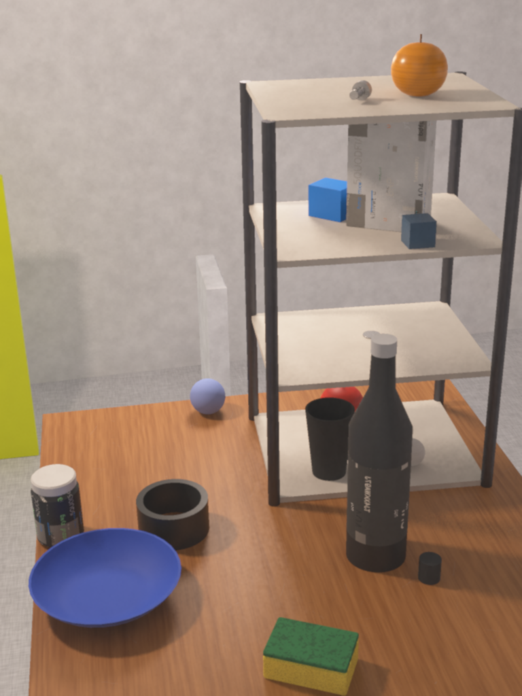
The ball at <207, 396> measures 5.5 cm across.
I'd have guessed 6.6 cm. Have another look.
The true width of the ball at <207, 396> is 5.5 cm.
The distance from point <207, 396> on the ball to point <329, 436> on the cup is 27.2 cm.
